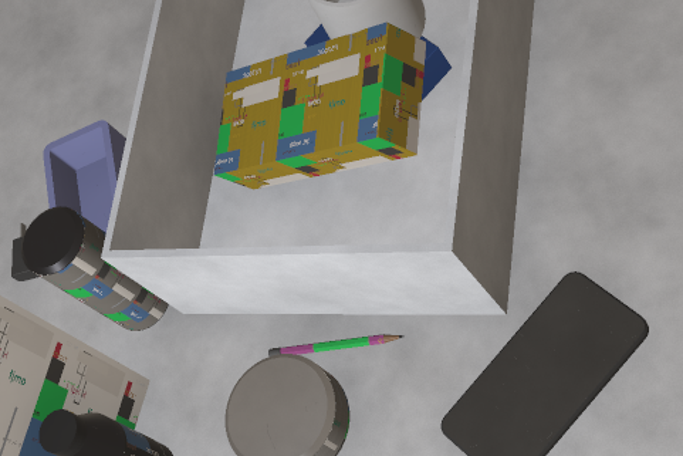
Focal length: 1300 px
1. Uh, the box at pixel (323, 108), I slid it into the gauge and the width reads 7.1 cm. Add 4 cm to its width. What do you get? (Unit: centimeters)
11.1 cm
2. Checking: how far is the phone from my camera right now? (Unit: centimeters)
roughly 64.8 cm
